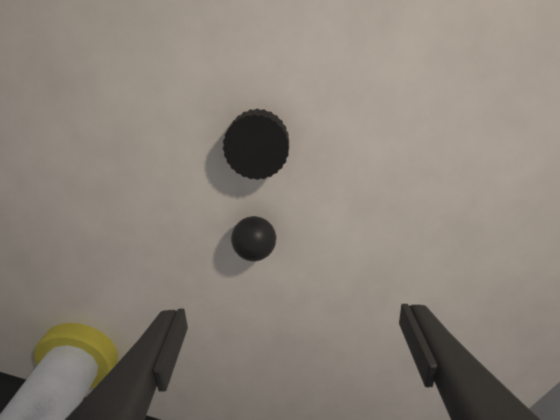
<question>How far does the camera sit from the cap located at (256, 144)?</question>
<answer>11.6 inches</answer>
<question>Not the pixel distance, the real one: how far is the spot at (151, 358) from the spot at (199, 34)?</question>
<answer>10.6 inches</answer>
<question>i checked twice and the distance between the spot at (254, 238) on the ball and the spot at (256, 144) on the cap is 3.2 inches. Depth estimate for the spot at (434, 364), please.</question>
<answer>3.1 inches</answer>
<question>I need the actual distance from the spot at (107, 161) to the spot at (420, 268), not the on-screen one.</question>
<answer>12.7 inches</answer>
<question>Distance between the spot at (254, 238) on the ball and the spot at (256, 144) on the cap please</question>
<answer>3.2 inches</answer>
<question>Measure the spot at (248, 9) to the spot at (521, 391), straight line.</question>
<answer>20.8 inches</answer>
